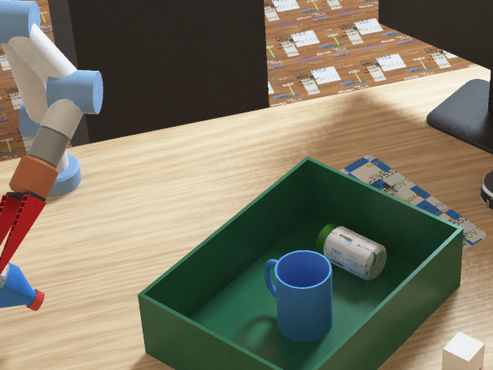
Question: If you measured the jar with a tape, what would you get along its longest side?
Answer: approximately 11 cm

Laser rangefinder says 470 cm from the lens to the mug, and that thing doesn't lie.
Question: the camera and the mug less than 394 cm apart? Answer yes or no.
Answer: no

